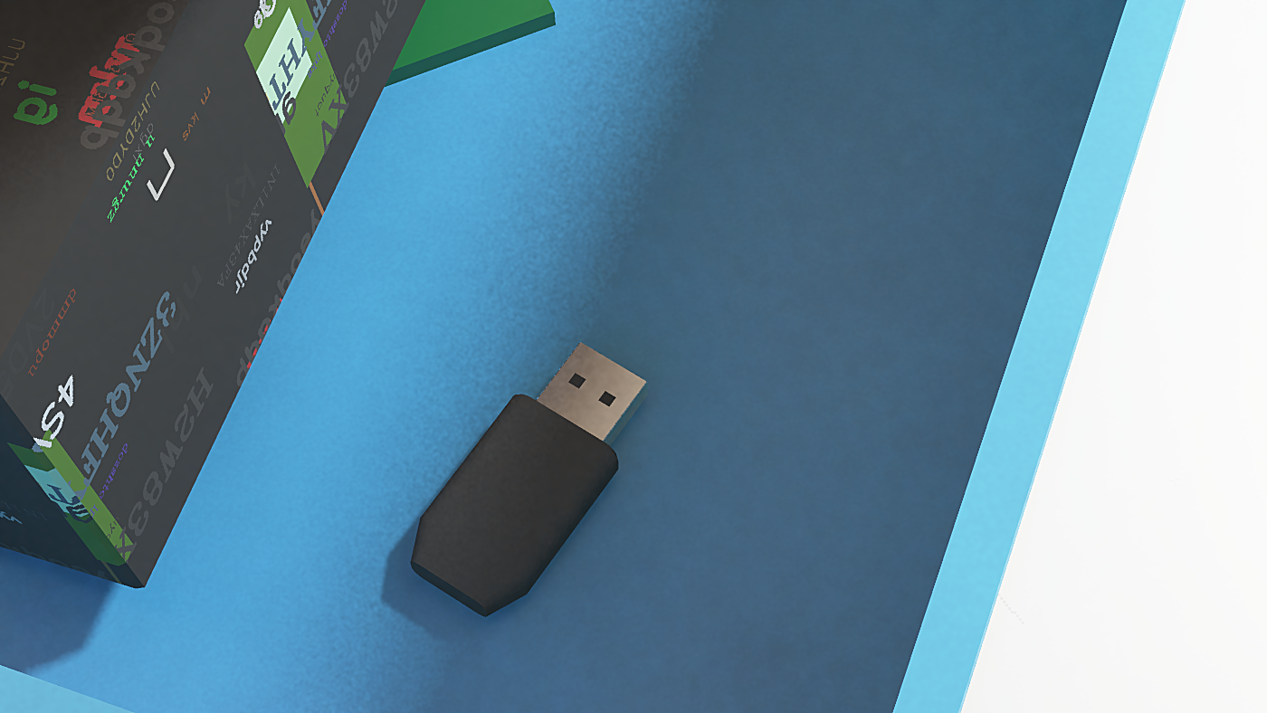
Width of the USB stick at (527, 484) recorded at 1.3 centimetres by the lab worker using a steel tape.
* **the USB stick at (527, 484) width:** 1.3 centimetres
